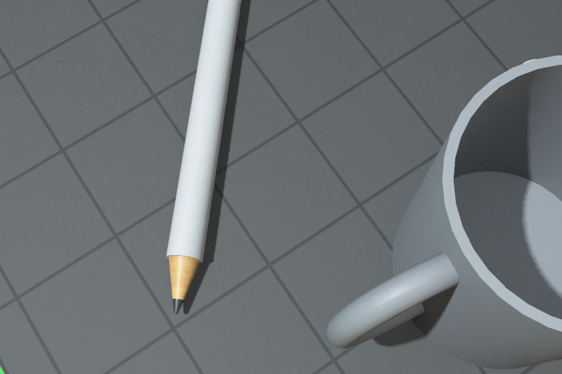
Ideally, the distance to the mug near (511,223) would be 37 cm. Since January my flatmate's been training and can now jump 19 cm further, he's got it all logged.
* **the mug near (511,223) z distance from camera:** 29 cm
